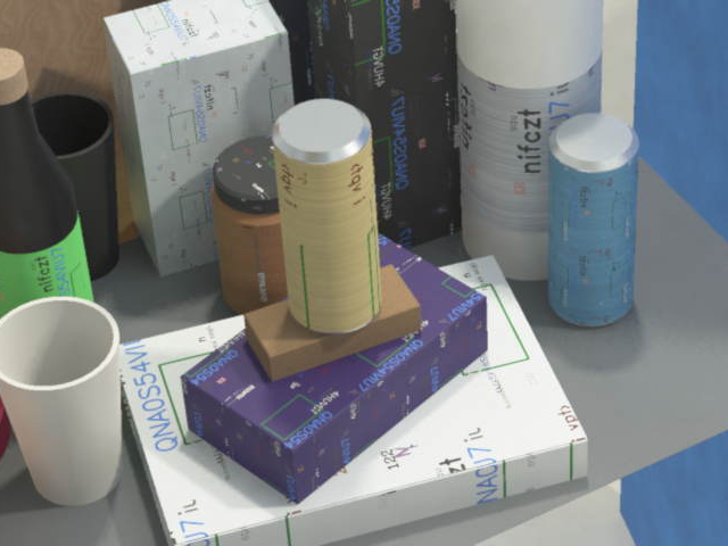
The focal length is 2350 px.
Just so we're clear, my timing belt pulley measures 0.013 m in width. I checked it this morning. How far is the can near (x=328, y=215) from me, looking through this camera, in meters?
1.26 m.

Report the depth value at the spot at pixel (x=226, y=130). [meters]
1.46 m.

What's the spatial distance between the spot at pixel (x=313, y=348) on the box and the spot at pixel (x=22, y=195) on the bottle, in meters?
0.19 m.

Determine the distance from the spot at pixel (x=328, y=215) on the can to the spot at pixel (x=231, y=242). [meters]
0.18 m.

